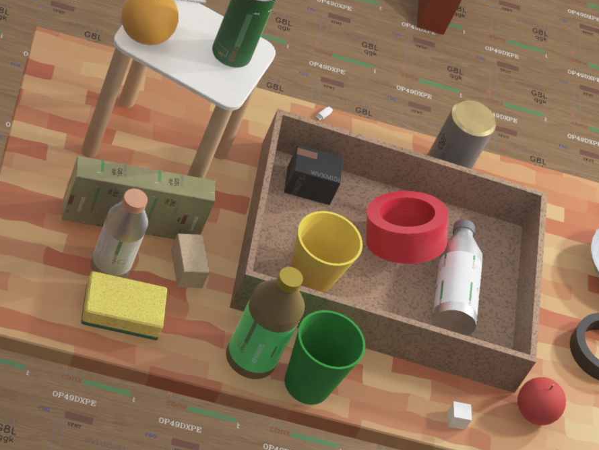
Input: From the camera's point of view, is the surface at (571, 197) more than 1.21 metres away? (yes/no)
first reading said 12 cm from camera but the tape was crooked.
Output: Yes.
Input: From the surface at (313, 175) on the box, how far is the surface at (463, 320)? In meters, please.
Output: 0.29 metres.
